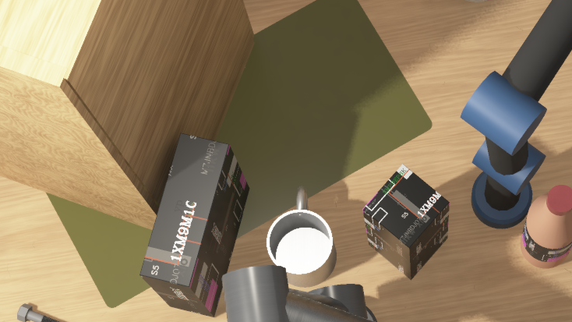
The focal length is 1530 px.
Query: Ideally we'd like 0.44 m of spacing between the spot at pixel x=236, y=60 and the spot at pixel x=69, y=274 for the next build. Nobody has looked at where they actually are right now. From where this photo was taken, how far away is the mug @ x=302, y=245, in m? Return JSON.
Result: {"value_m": 1.85}
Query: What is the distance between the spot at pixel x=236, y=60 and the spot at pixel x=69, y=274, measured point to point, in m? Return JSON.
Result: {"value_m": 0.33}
